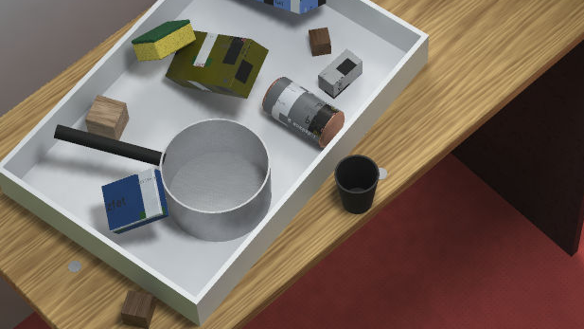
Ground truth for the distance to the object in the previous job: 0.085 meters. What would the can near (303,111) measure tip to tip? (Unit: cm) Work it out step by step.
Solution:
Depth ≈ 289.4 cm
Edge pixels: (267, 89), (337, 133)
Size in the image = √((337 − 267)² + (133 − 89)²) = 83 px
Focal length ≈ 1820 px
Real size = depth × size in the image / focal length = 289.4 × 83 / 1820 = 13.2 cm
